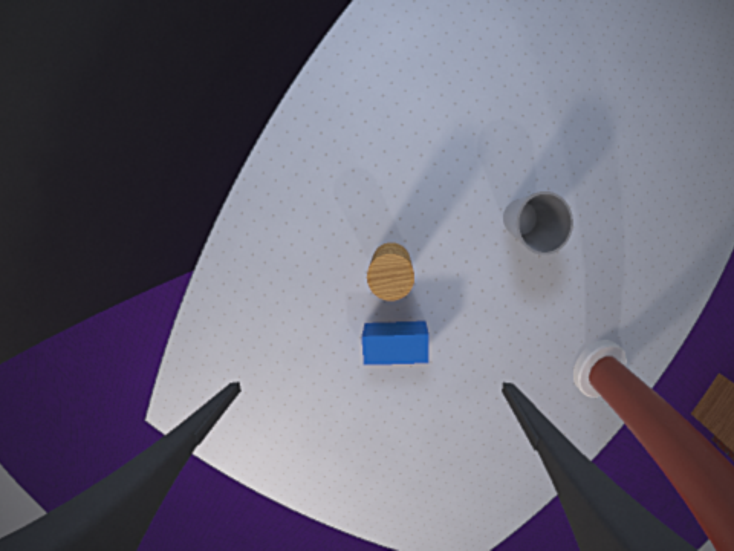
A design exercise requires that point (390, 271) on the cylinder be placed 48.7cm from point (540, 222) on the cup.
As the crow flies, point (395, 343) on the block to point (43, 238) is 59.1cm.
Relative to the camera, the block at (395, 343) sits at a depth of 41.3cm.
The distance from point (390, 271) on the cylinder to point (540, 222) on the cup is 20.4cm.
